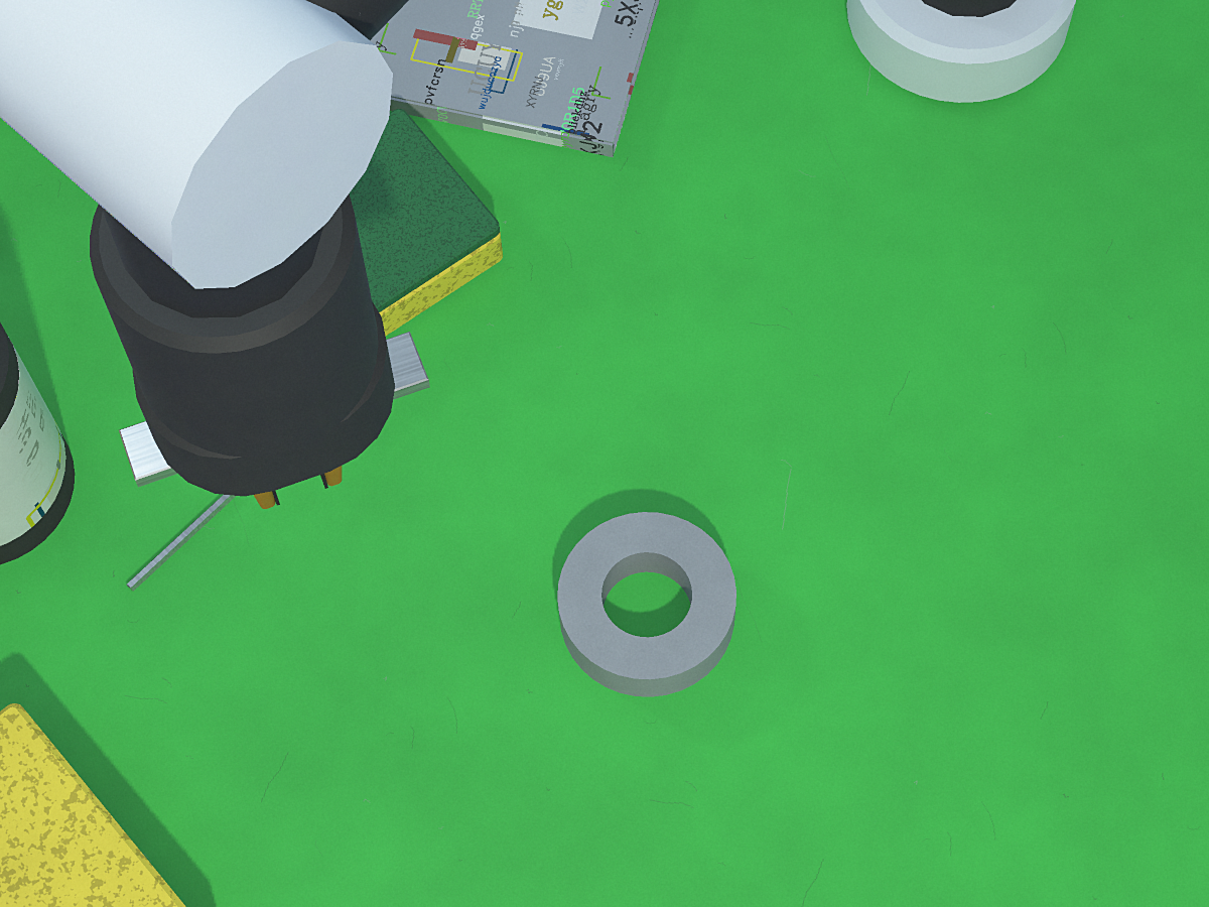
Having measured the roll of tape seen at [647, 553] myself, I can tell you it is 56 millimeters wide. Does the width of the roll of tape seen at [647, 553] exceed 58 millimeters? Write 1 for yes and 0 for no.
0

